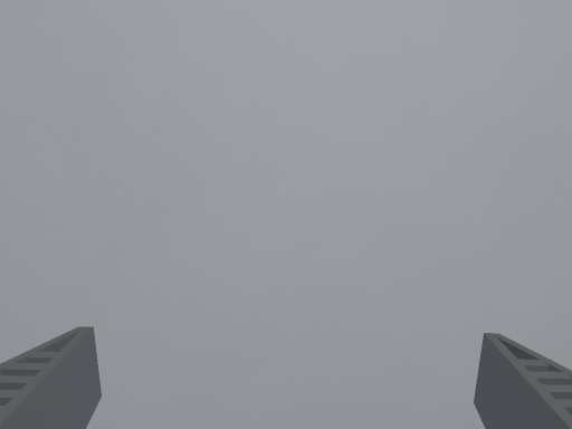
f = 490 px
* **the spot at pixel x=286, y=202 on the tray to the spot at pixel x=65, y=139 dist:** 0.05 metres
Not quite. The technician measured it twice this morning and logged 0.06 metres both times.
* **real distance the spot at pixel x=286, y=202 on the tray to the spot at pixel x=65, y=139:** 0.06 metres
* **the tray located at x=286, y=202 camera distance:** 0.13 metres
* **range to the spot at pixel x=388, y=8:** 0.12 metres
